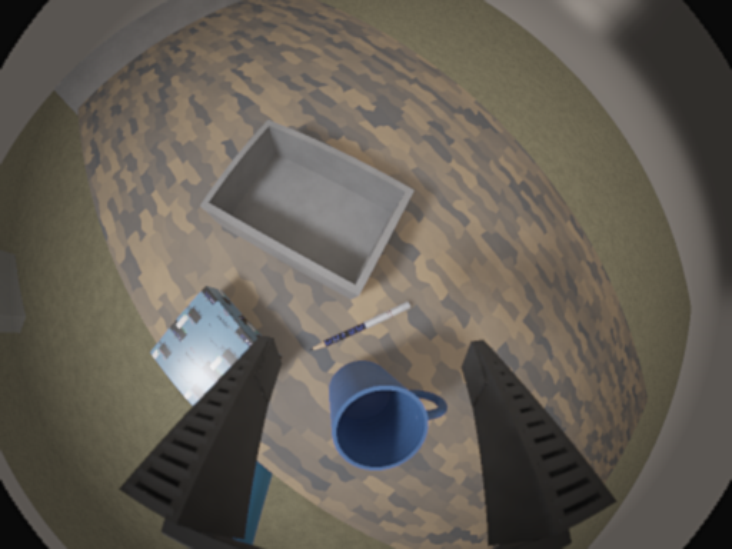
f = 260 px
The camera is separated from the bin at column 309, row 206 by 0.305 m.
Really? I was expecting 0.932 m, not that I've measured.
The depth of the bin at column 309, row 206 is 0.305 m.
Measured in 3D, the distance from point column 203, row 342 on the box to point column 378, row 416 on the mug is 0.208 m.
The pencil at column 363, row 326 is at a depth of 0.288 m.
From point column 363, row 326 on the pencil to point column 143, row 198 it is 0.364 m.
